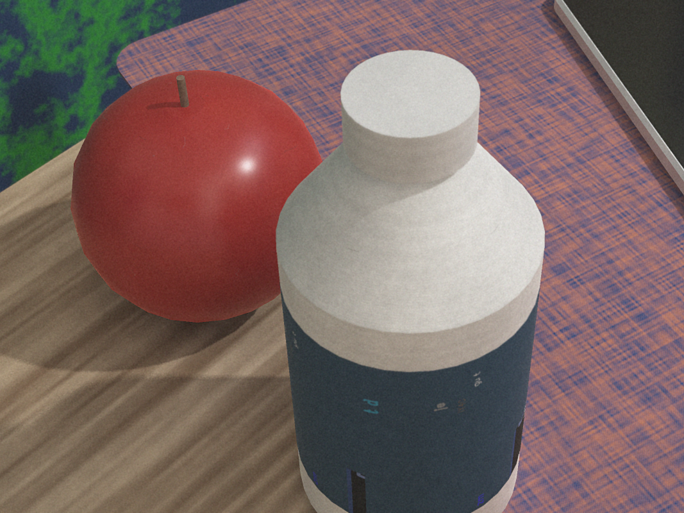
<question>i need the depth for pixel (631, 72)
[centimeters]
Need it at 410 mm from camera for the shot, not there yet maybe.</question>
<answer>~47.2 centimetres</answer>
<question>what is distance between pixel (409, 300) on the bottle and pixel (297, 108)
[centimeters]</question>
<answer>~22.2 centimetres</answer>
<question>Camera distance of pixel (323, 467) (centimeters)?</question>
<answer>~32.7 centimetres</answer>
